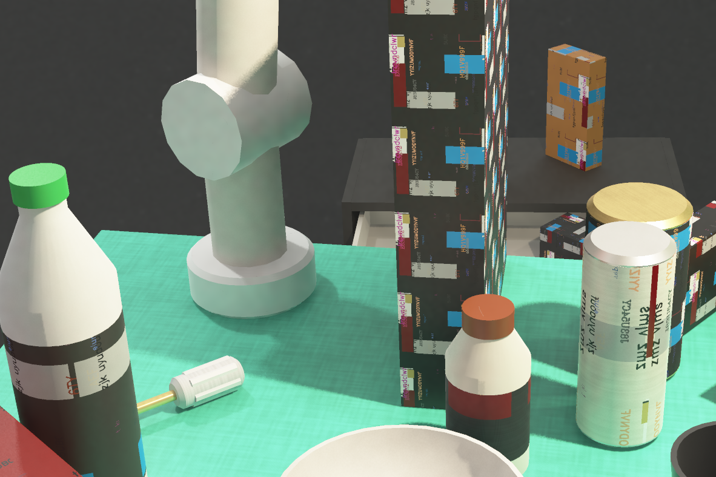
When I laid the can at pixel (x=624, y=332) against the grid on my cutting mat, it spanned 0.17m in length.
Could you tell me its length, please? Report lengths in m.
0.17

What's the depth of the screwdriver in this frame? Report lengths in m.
1.018

